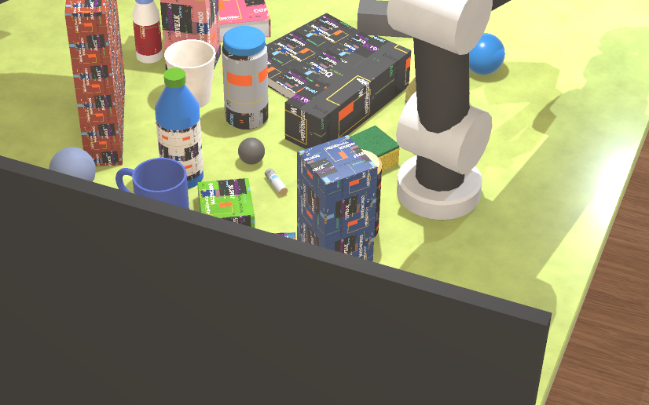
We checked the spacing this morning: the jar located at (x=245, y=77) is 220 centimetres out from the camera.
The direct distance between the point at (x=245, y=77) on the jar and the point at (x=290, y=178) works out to 19 centimetres.
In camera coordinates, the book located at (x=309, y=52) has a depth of 242 centimetres.
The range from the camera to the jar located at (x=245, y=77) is 220 centimetres.
